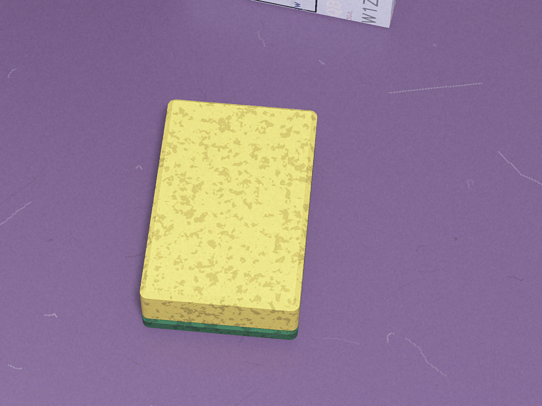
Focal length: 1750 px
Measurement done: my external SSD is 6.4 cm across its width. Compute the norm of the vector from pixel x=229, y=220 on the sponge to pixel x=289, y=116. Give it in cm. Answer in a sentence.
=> From pixel x=229, y=220 on the sponge to pixel x=289, y=116 it is 5.2 cm.
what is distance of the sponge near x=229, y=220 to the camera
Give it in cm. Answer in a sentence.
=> The camera sees the sponge near x=229, y=220 at a depth of 63.9 cm.
